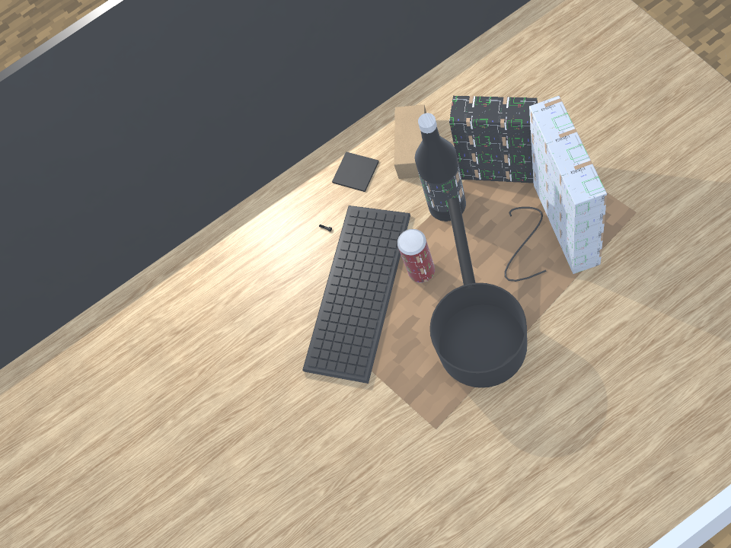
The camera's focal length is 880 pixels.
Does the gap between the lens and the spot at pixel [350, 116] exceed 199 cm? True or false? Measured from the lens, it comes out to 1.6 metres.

false

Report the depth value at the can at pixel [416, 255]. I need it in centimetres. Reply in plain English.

Depth: 118 cm.

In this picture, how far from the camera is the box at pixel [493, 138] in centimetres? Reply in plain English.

The camera is 120 cm from the box at pixel [493, 138].

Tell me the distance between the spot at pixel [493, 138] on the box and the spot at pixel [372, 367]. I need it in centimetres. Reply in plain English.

36 cm

